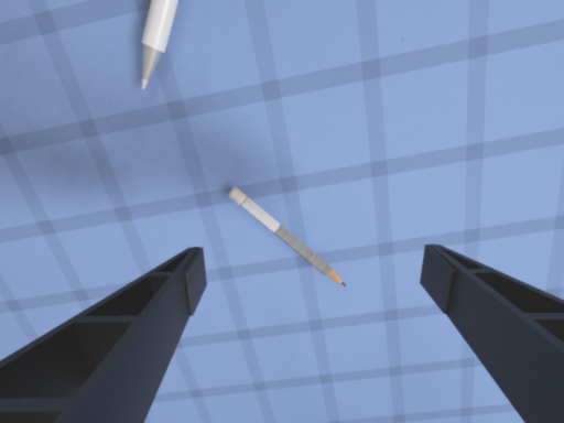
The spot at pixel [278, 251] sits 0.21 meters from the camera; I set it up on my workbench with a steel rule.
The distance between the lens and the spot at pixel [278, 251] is 0.21 meters.
